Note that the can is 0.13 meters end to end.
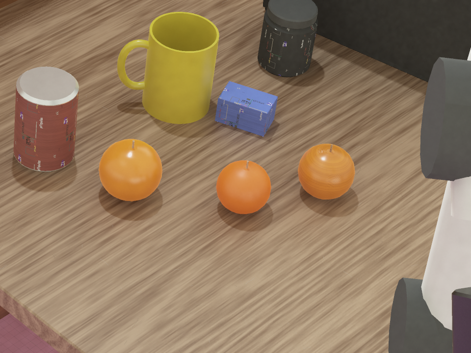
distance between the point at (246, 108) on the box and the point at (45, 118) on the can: 0.28 meters
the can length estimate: 0.13 meters
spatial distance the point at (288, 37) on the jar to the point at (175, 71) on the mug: 0.19 meters
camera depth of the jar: 2.13 meters
